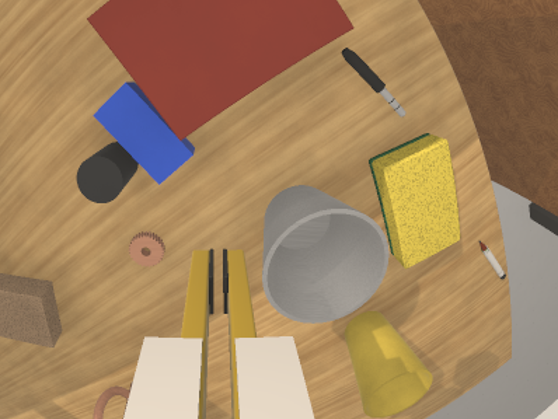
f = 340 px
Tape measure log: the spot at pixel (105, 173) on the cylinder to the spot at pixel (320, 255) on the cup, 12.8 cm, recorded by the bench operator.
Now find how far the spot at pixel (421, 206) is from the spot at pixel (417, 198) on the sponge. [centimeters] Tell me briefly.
0.7 cm

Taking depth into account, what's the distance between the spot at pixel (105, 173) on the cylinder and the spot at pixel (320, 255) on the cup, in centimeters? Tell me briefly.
It's 12.8 cm, as stated.

